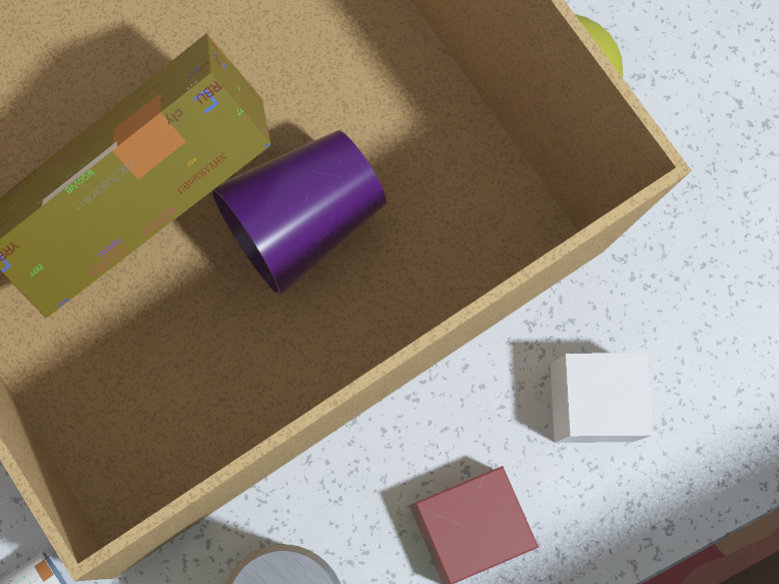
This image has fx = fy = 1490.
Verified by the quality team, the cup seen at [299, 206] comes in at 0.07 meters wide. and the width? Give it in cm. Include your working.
Real span = 7.0 cm (your figure)
No estimate is needed, so the answer is 7.0 cm.
